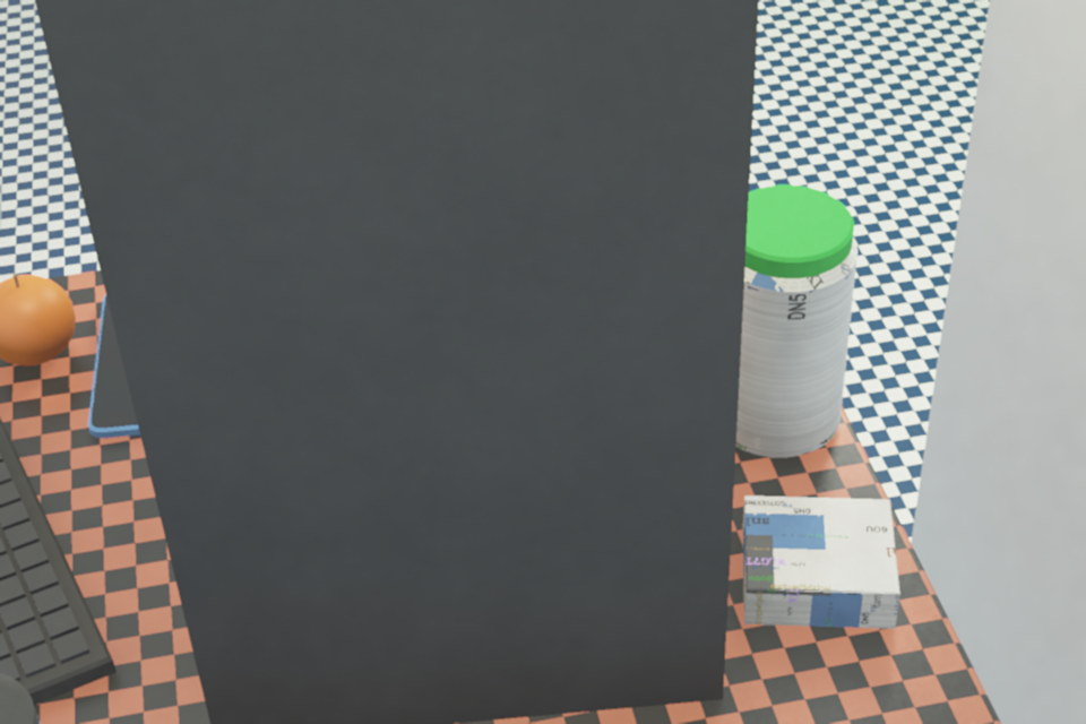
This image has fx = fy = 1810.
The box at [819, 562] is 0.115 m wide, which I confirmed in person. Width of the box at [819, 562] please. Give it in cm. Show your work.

Physical size ≈ 11.5 cm, as given
Answer: 11.5 cm
